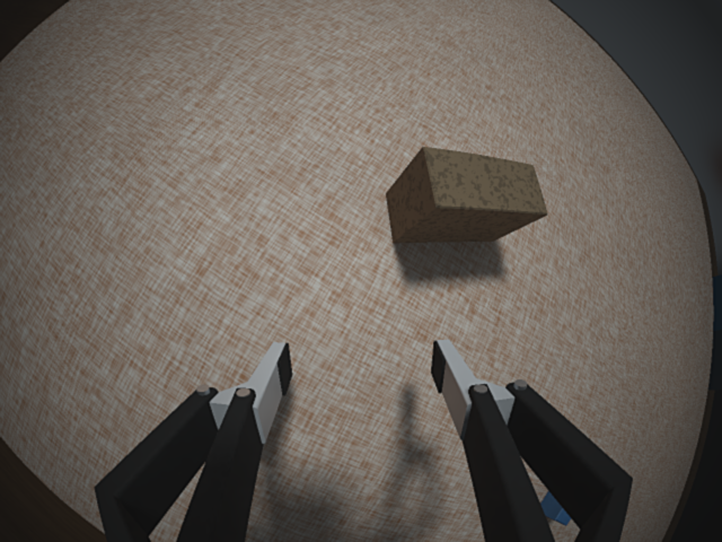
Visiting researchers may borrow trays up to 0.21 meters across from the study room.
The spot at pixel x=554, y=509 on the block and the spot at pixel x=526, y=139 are 0.33 meters apart.
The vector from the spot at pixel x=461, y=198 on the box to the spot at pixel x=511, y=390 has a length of 0.09 meters.
